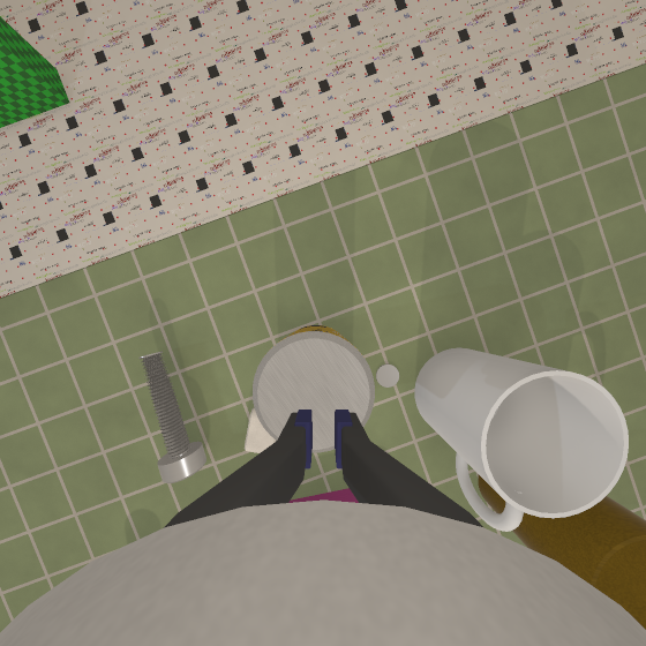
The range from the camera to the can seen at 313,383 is 15.4 cm.
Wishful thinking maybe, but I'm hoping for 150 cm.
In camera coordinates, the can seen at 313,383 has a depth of 15.4 cm.
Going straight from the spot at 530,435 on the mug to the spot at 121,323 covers 38.7 cm.
